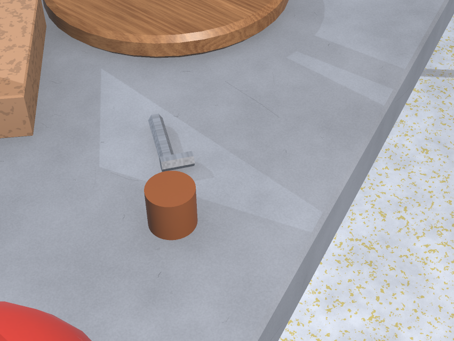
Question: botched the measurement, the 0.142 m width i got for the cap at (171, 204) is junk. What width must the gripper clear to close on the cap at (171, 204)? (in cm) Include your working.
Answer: Depth ≈ 28.5 cm
Edges: (146, 206), (196, 203)
Size in the image = sqrt((196 - 146)^2 + (206 - 203)^2) = 50 px
Focal length ≈ 740 px
True size = depth * size in the image / focal length = 28.5 * 50 / 740 = 1.9 cm
